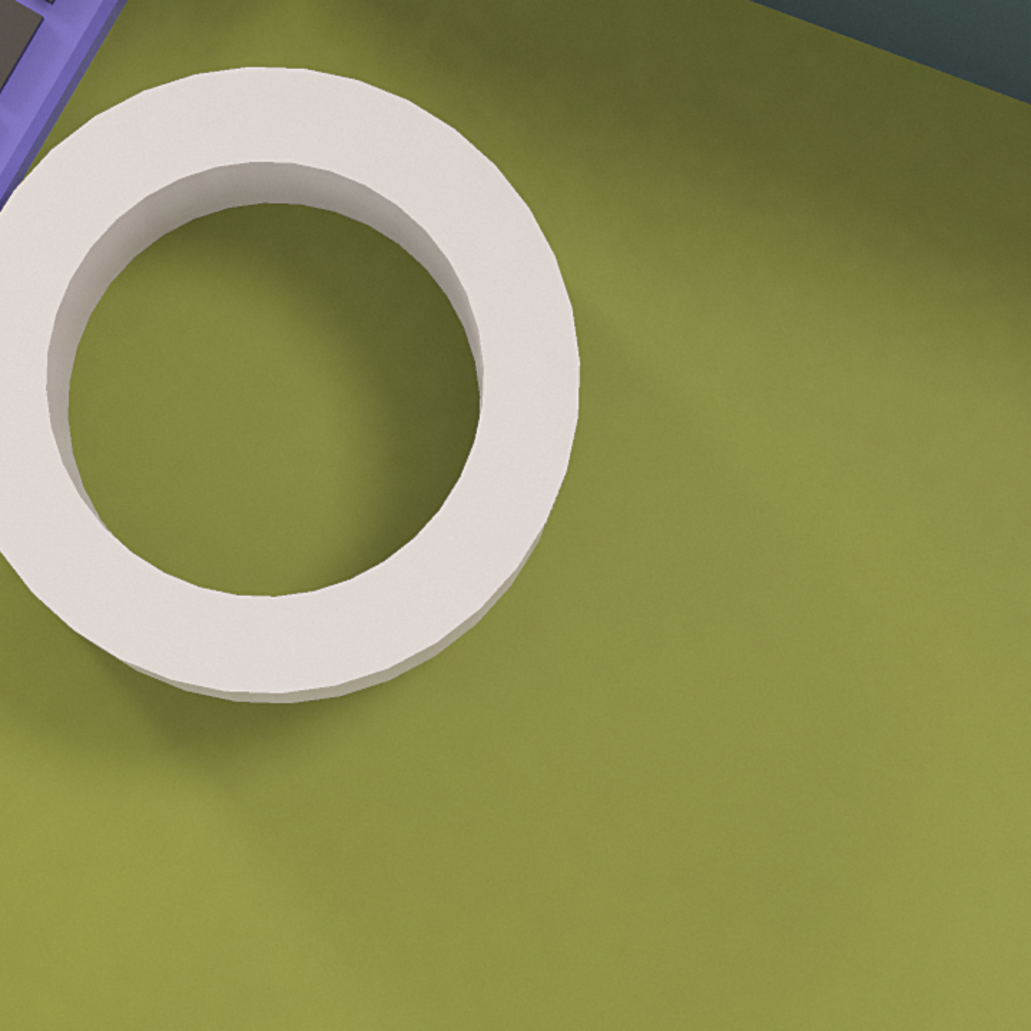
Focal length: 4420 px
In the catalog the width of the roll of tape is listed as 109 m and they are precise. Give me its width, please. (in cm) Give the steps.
109 m can't be right, so I'll go by the picture.
Distance ≈ 76.5 cm
Opposite edges: (0, 215), (533, 548)
Span in pixels = √((533 - 0)² + (548 - 215)²) = 628 px
Actual span = distance × span in pixels / focal length = 76.5 × 628 / 4420 = 10.9 cm
